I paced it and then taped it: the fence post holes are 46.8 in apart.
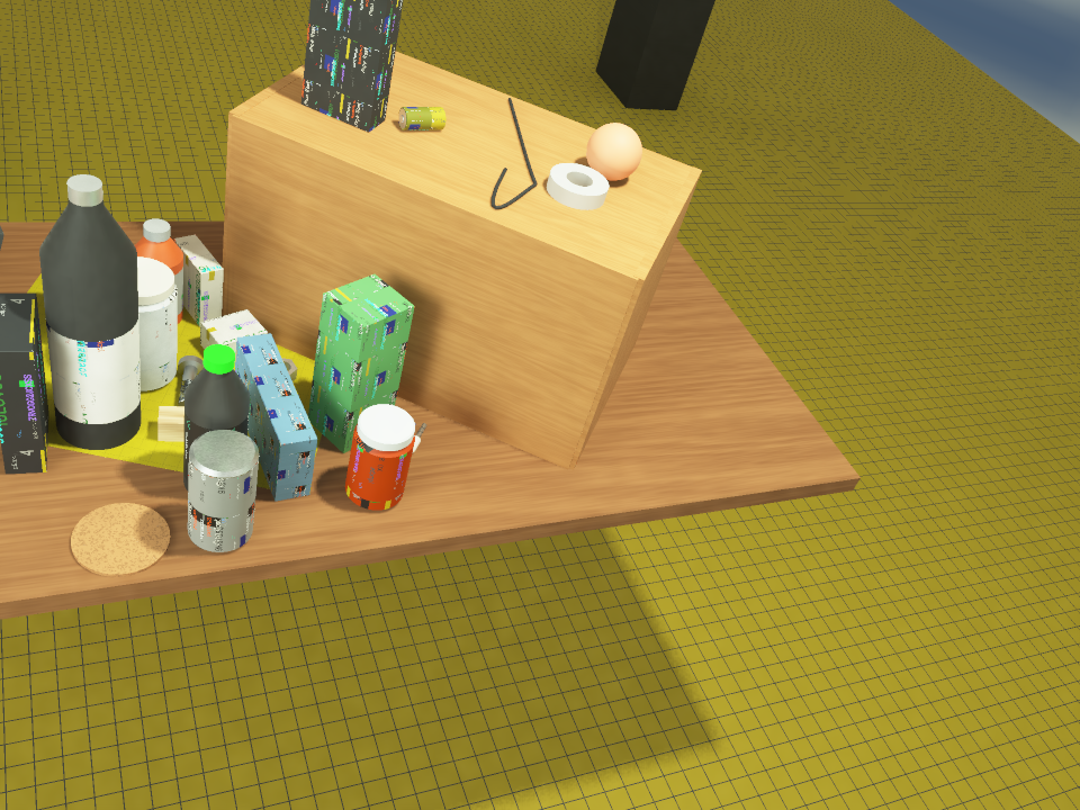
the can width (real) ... 2.5 in.
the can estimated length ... 5.1 in.
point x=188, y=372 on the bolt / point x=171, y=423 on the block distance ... 3.7 in.
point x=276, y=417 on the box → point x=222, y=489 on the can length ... 5 in.
